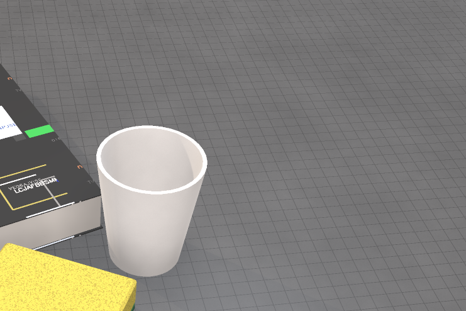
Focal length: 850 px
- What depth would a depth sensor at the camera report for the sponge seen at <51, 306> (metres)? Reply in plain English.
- Relative to the camera, the sponge seen at <51, 306> sits at a depth of 0.573 metres.
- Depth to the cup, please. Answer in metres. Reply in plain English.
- The cup is at a depth of 0.587 metres.
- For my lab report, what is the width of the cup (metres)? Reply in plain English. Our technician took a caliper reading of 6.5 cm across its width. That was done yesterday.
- The true width of the cup is 0.065 metres.
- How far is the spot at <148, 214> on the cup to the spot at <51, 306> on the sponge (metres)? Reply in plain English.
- Between the spot at <148, 214> on the cup and the spot at <51, 306> on the sponge, the distance is 0.086 metres.
